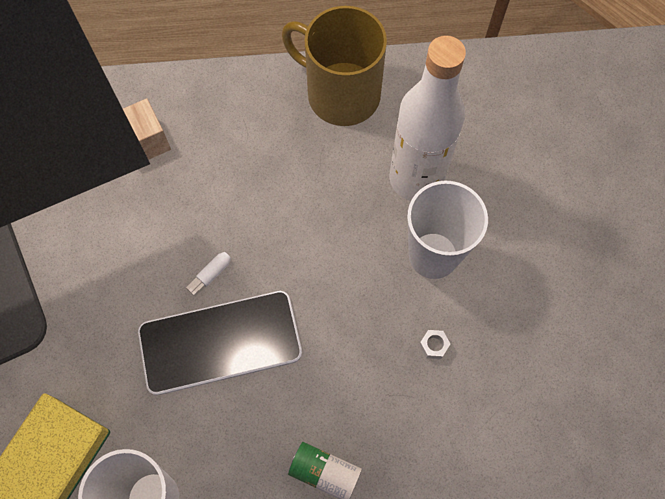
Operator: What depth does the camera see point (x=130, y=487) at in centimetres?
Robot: 70.2
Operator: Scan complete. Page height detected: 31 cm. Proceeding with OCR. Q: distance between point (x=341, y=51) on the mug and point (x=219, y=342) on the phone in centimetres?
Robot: 35
